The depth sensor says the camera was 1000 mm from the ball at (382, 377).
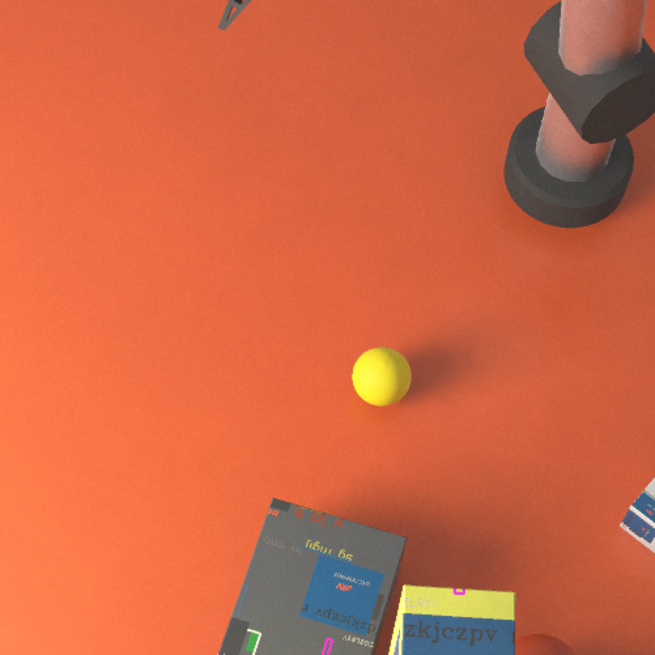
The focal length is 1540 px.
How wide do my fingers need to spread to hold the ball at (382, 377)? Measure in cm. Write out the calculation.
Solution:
Distance from the camera = 100.0 cm (your figure)
Endpoints: (361, 355), (402, 396)
Apparent size = √((402 - 361)² + (396 - 355)²) = 58 px
True size = distance from the camera · apparent size / focal length = 100.0 · 58 / 1540 = 3.8 cm
